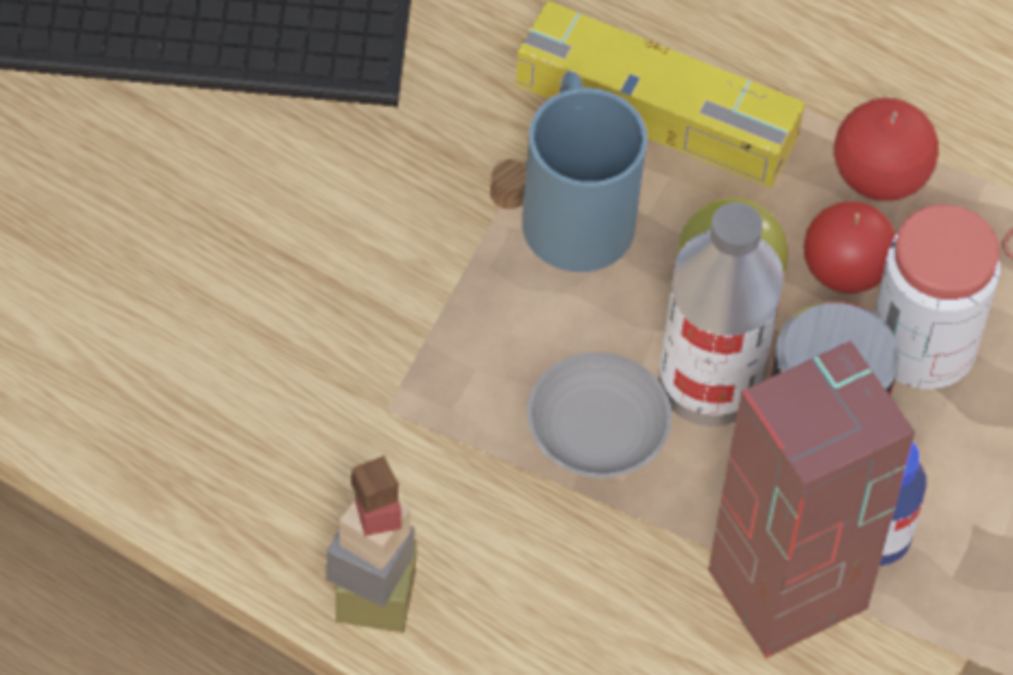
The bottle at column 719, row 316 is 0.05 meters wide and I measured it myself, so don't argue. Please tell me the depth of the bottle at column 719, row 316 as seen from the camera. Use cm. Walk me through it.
Actual span = 5.0 cm (your figure)
Endpoints: (670, 305), (773, 322)
Span in pixels = √((773 − 670)² + (322 − 305)²) = 104 px
Focal length ≈ 3880 px
Distance from the camera = focal length × actual span / span in pixels = 3880 × 5.0 / 104 = 186.5 cm
